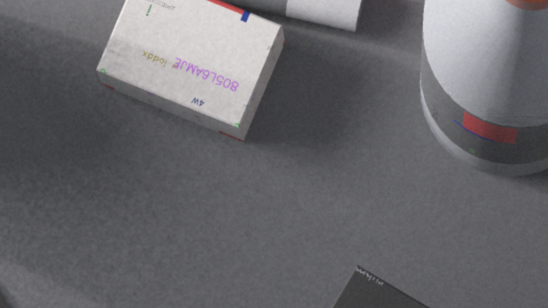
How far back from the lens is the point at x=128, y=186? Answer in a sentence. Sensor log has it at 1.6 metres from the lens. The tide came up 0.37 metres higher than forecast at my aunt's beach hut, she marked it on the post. The depth is 1.6 metres.
